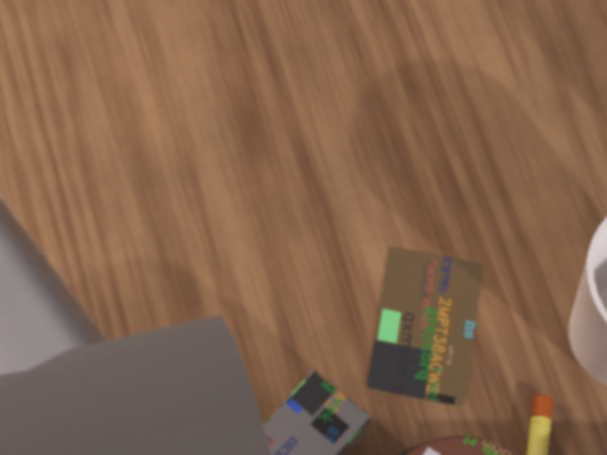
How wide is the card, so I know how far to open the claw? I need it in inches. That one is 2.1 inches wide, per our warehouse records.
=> 2.1 inches
